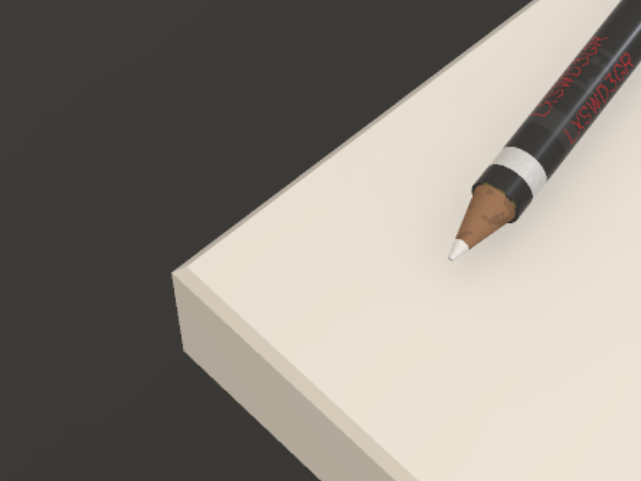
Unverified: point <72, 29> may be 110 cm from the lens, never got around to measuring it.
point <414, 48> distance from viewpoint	93.7 cm
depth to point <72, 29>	78.3 cm
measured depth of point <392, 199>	46.6 cm
